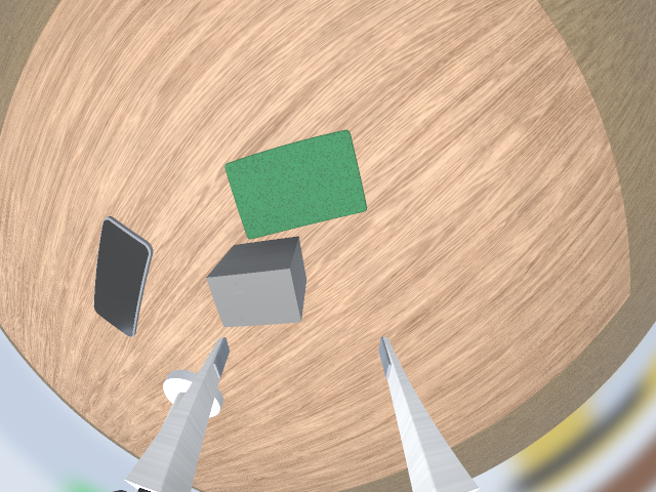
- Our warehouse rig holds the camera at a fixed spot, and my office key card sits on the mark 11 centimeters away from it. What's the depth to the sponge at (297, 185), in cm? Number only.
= 20
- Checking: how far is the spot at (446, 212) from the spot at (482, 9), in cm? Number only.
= 22
